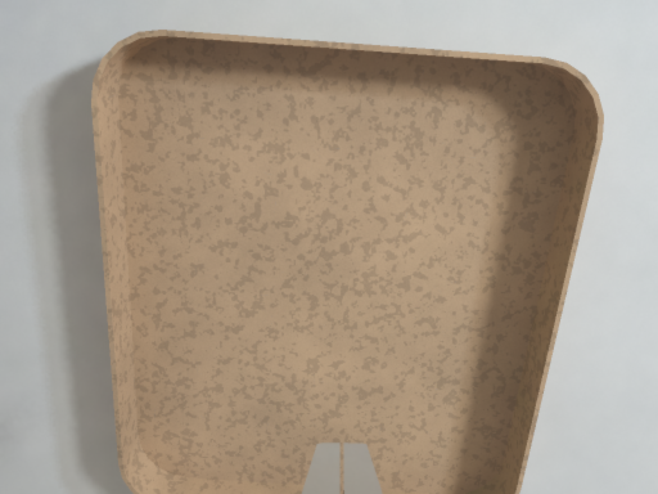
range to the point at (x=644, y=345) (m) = 0.266
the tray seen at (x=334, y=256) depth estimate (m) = 0.25
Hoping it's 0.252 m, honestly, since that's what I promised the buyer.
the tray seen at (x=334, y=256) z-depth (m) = 0.25
